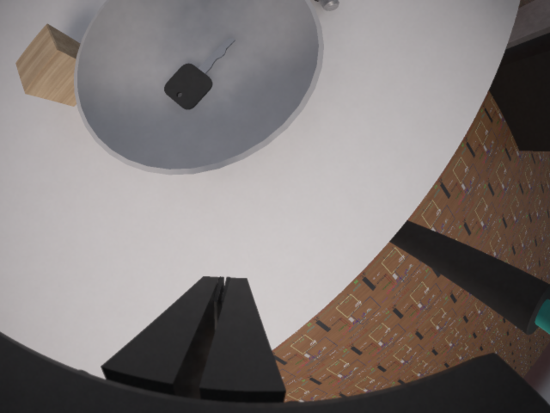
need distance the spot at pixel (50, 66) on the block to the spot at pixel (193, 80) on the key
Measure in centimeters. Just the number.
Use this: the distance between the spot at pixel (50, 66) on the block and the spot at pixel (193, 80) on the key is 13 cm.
13
